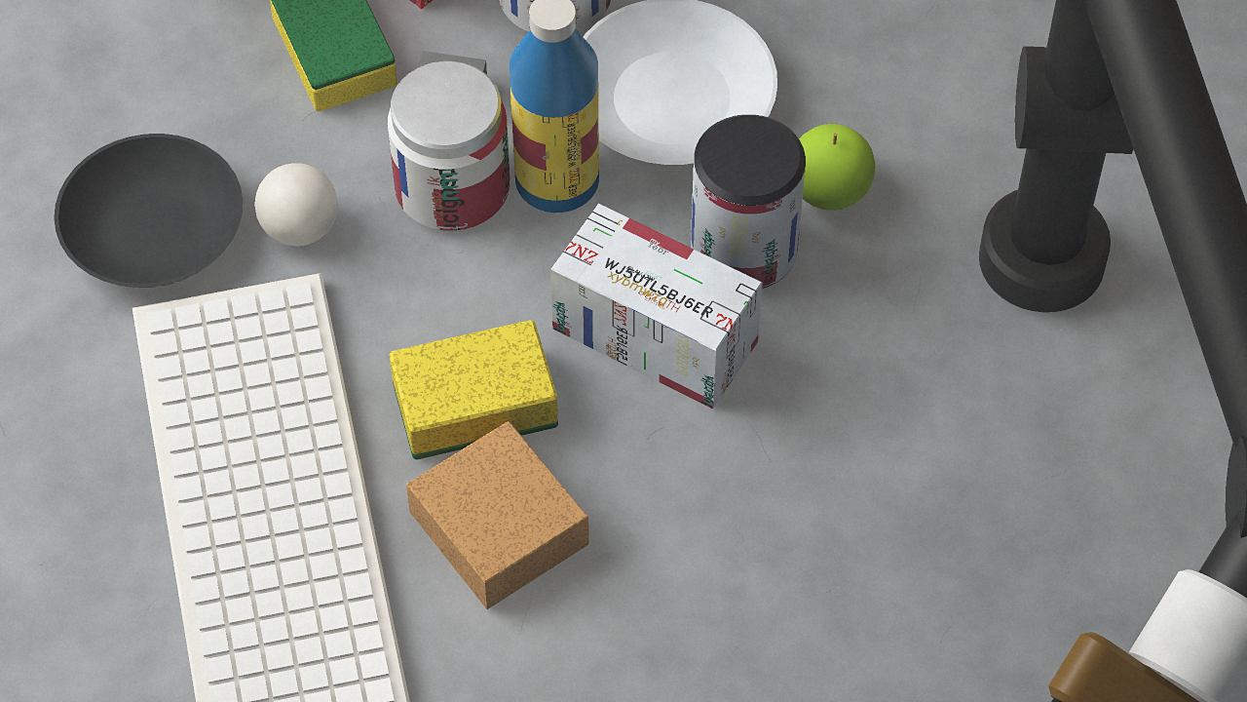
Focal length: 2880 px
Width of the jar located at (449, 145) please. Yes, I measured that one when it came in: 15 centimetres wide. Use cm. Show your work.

Actual span ≈ 15.0 cm (given)
Answer: 15.0 cm
